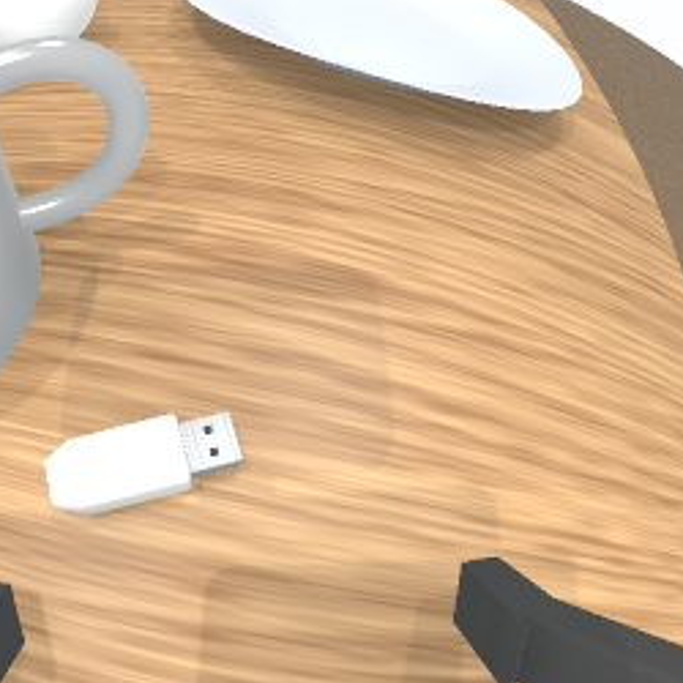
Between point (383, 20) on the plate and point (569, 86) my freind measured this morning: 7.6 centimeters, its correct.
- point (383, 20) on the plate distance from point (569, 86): 7.6 centimeters
